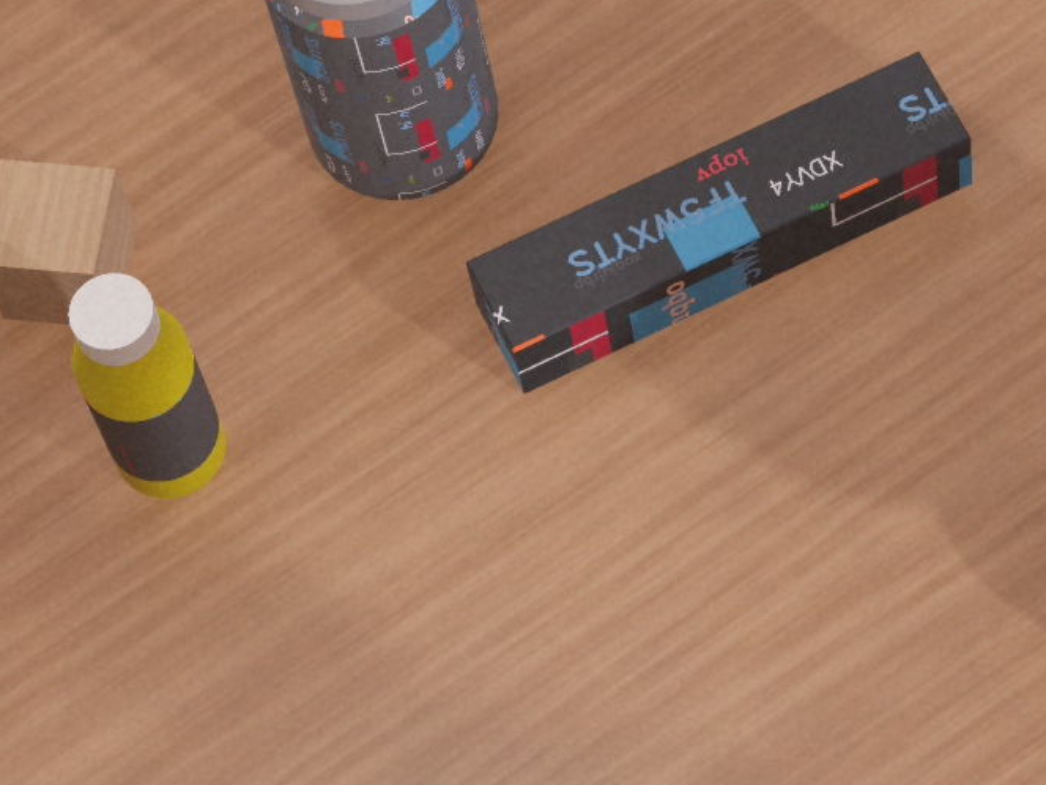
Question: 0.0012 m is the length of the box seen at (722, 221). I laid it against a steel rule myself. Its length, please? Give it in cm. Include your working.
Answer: 0.0012 m can't be right, so I'll go by the picture.
Depth ≈ 157.7 cm
Edges: (490, 330), (956, 112)
Apparent span = √((956 - 490)² + (330 - 112)²) = 514 px
Focal length ≈ 4250 px
Actual span = depth × apparent span / focal length = 157.7 × 514 / 4250 = 19.1 cm
